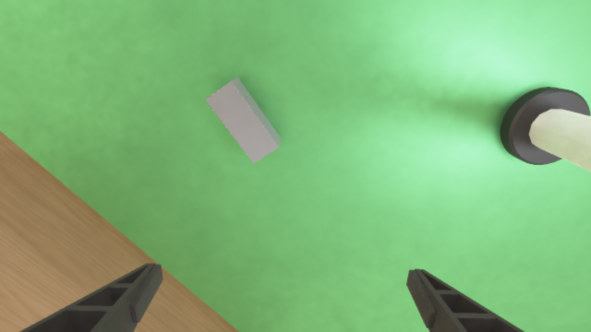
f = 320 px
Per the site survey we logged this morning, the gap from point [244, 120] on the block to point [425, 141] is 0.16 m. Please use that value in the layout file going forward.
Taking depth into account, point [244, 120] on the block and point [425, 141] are 0.16 m apart.
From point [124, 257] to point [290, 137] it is 0.423 m.
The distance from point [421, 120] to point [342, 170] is 0.081 m.
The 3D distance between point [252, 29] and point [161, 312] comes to 0.487 m.
